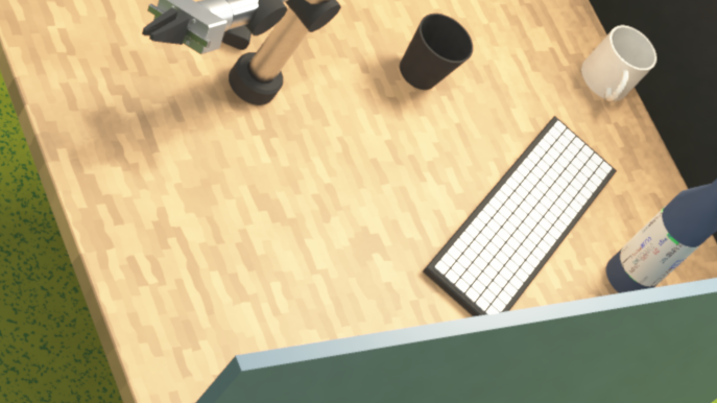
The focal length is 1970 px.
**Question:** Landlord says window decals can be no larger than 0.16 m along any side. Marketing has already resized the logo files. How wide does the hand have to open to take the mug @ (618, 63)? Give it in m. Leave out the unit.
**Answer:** 0.08

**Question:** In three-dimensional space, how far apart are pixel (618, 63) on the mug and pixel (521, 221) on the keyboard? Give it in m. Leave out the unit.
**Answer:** 0.37

